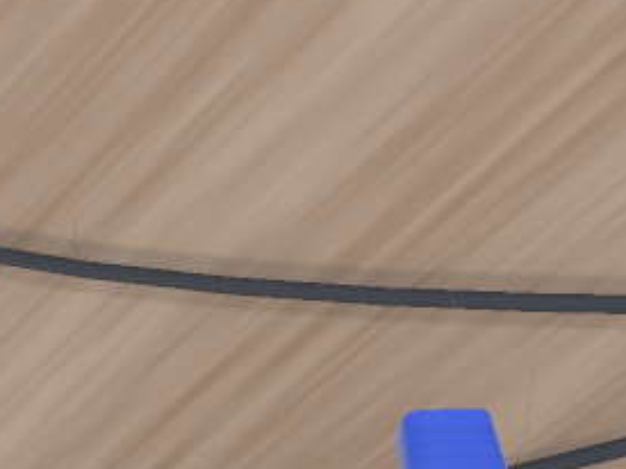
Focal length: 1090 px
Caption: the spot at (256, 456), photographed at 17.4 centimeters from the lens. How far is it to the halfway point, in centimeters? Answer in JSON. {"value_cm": 8.7}
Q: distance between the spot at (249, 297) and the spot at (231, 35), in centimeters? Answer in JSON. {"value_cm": 4}
